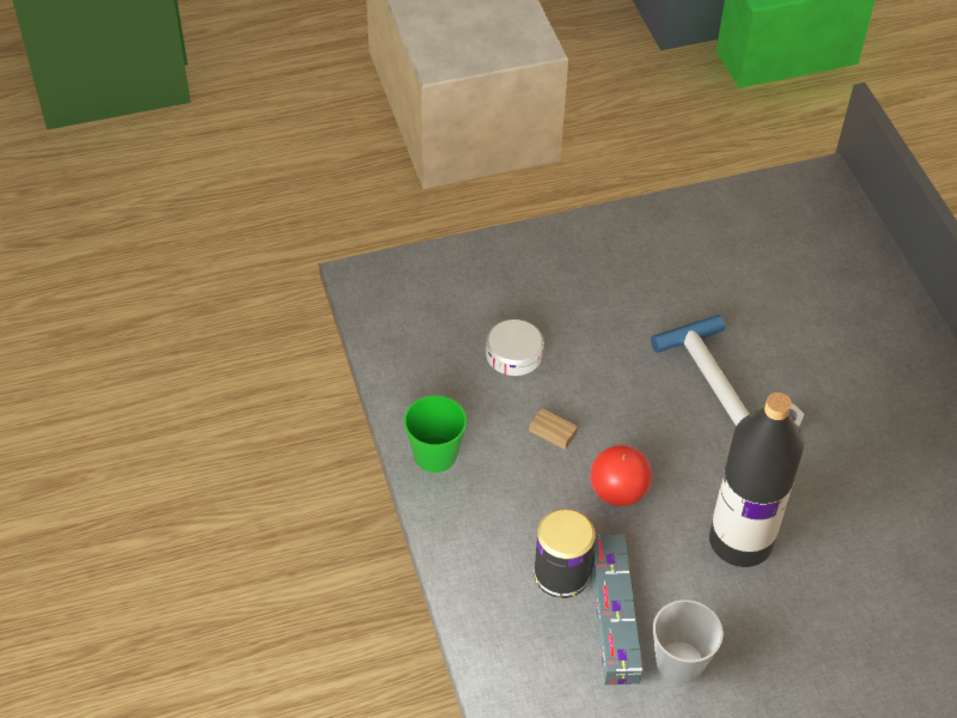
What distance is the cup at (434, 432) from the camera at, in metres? Roughly 2.27 metres.
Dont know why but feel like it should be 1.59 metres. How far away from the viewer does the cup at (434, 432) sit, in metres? Depth: 2.27 metres.
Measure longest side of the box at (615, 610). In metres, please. close to 0.2 metres
